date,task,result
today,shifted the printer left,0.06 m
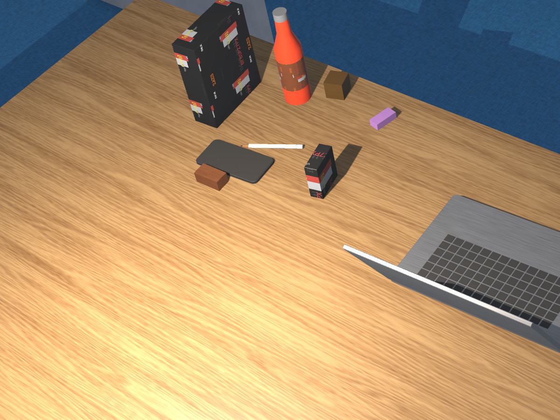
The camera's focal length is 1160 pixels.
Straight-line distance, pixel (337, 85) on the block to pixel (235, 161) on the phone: 0.28 m.
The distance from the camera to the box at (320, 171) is 2.29 m.
